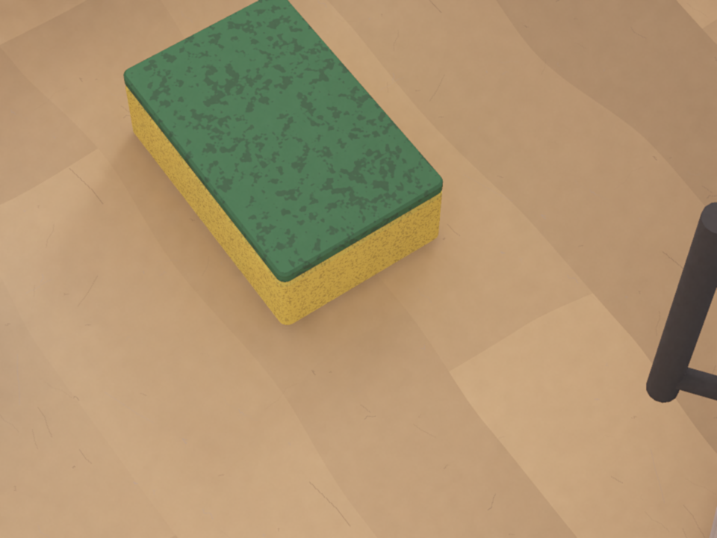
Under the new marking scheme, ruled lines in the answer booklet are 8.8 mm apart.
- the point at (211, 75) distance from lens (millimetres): 652
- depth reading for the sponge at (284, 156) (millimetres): 633
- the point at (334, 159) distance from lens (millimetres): 632
